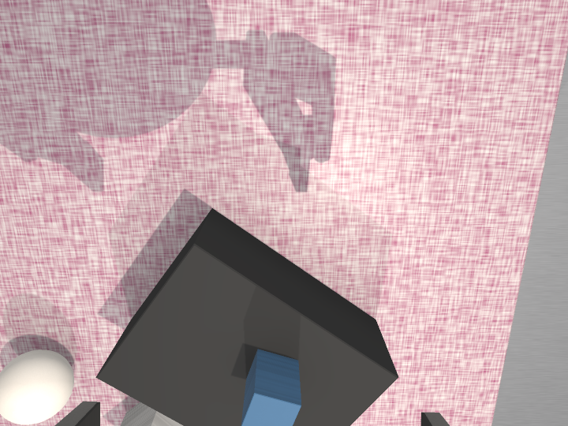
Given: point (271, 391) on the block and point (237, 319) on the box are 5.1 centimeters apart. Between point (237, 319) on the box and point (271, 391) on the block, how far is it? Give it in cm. 5.1 centimeters
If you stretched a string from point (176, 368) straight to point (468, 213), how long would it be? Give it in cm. Roughly 25.2 centimeters
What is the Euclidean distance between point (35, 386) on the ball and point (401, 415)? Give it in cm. Roughly 32 centimeters
